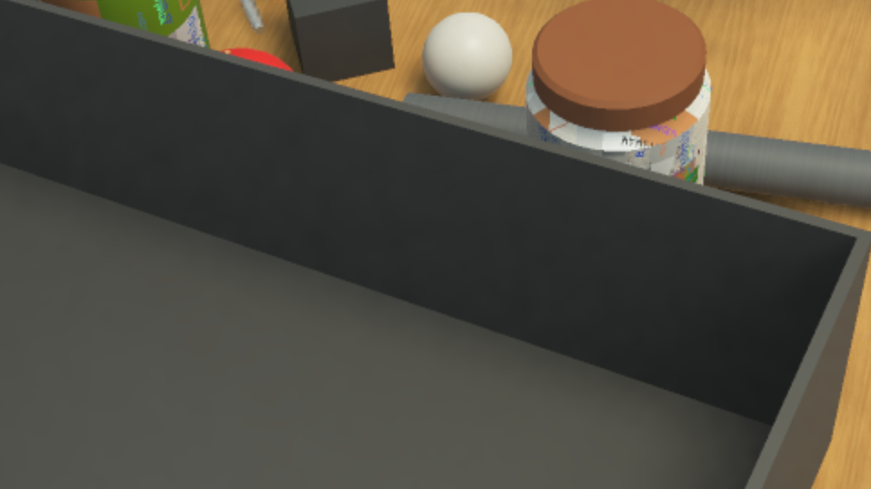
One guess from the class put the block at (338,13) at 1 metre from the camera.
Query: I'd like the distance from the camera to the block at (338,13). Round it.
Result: It's roughly 0.76 metres from the lens.
